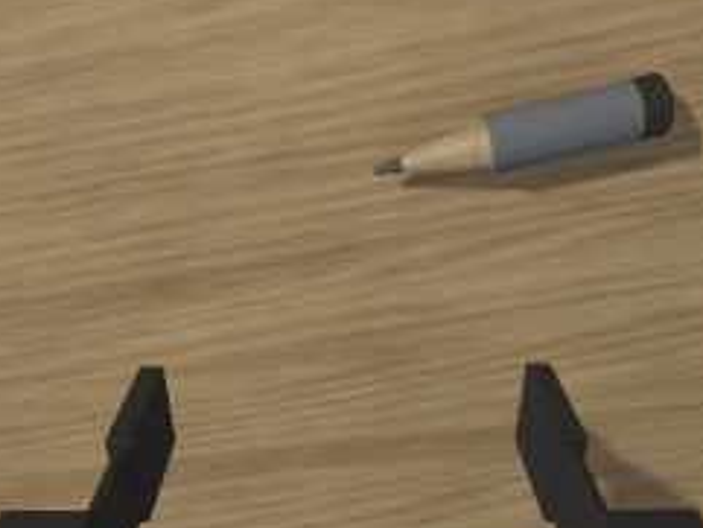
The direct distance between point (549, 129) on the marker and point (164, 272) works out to 138 millimetres.
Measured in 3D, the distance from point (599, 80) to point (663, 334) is 105 millimetres.
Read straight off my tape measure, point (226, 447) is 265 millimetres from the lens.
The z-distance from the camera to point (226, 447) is 265 millimetres.
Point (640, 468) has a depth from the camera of 279 millimetres.
